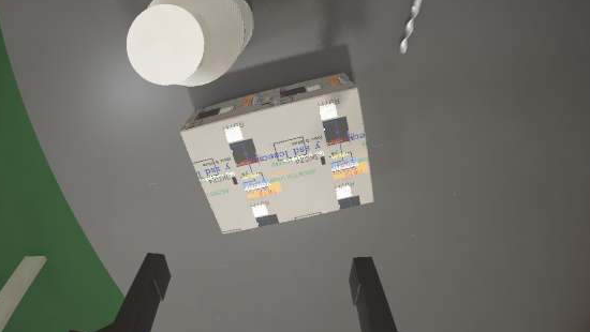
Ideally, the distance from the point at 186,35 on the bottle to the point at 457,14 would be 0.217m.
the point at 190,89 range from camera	0.233m
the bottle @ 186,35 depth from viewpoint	0.104m
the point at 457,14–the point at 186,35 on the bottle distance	0.211m
